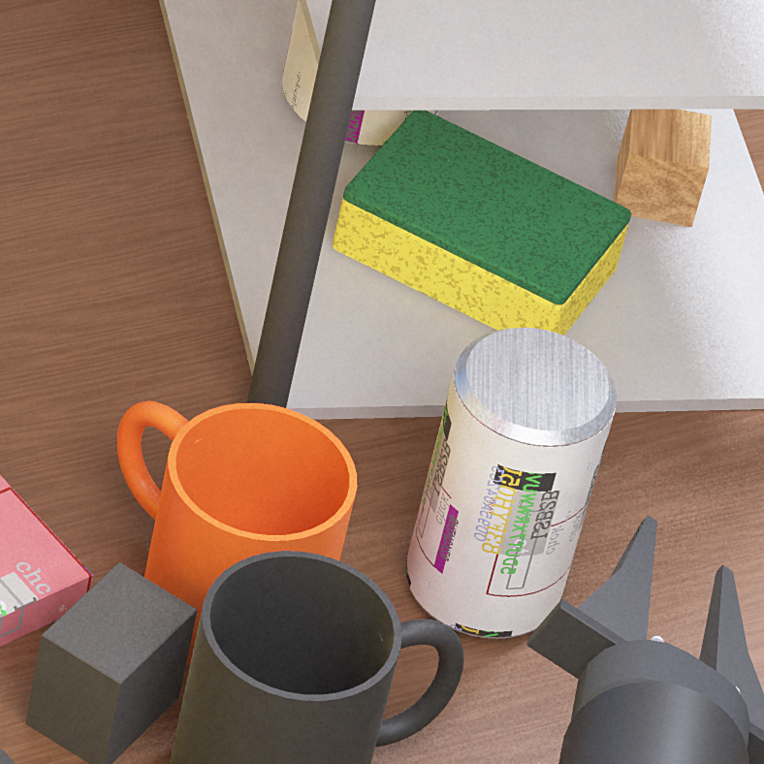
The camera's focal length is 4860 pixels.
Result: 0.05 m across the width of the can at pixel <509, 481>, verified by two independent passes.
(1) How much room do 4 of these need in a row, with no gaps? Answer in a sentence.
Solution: It works out to 0.2 m.
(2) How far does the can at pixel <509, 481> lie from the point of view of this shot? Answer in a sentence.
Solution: In camera coordinates, the can at pixel <509, 481> has a depth of 1.49 m.
